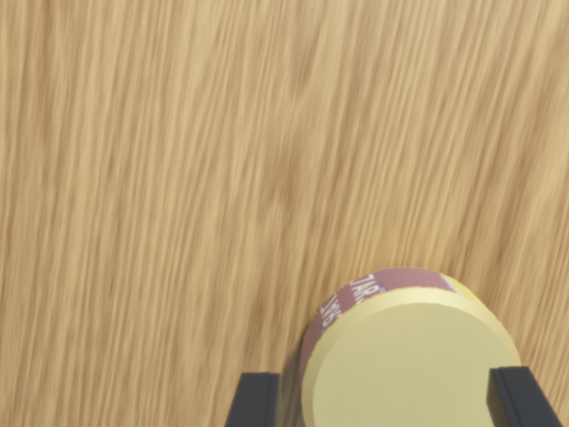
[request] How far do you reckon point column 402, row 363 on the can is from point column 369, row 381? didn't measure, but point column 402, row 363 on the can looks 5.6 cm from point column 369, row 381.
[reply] 1.4 cm.
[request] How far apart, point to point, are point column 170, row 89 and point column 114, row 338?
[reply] 10.4 cm.
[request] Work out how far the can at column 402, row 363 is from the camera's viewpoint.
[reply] 21.3 cm.
